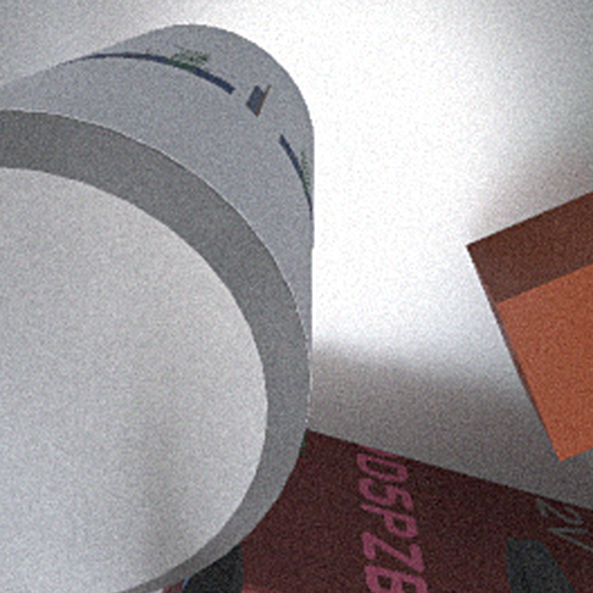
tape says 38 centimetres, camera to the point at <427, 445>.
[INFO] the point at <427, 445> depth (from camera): 38 centimetres
